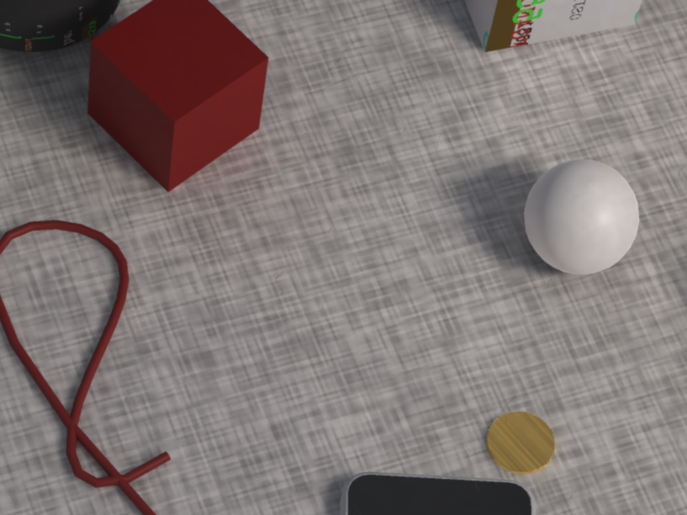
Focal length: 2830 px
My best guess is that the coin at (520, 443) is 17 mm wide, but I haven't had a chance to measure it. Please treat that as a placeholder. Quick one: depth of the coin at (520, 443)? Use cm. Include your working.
Actual size ≈ 2.5 cm
Endpoints: (488, 431), (552, 453)
Size in pixels = √((552 − 488)² + (453 − 431)²) = 68 px
Distance from the camera = focal length × actual size ÷ size in pixels = 2830 × 2.5 ÷ 68 = 104.0 cm
